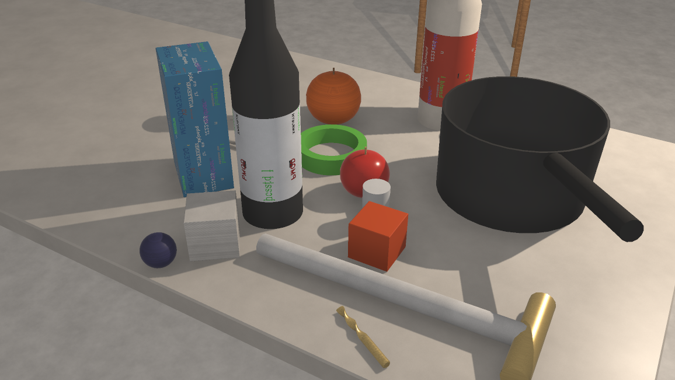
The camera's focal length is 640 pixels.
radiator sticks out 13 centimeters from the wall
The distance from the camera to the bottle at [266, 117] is 69 centimeters.
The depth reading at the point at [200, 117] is 77 centimeters.
